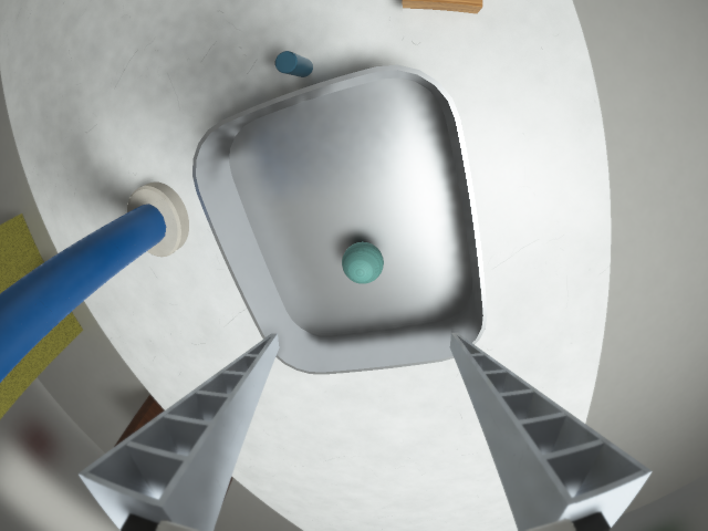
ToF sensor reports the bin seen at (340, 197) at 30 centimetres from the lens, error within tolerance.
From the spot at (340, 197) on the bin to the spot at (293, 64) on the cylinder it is 12.9 centimetres.
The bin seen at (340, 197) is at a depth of 30 centimetres.
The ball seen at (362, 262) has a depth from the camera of 28.6 centimetres.
